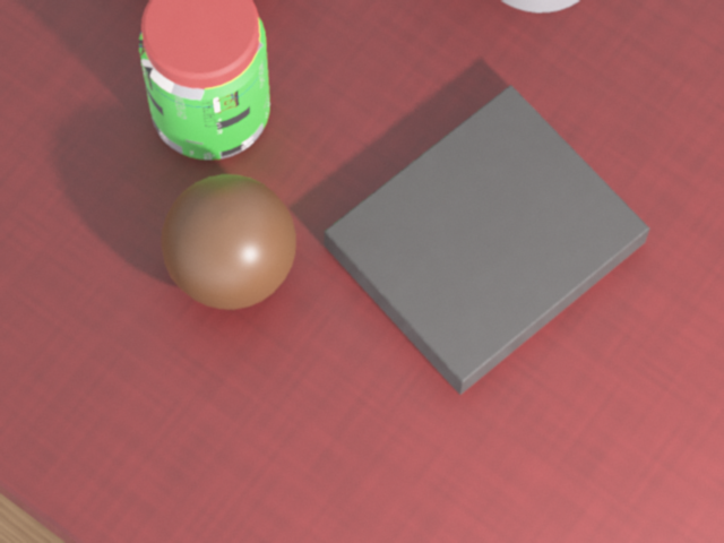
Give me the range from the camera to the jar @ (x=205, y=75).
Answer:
104 centimeters
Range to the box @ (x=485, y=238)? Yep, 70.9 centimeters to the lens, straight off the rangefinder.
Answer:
70.9 centimeters
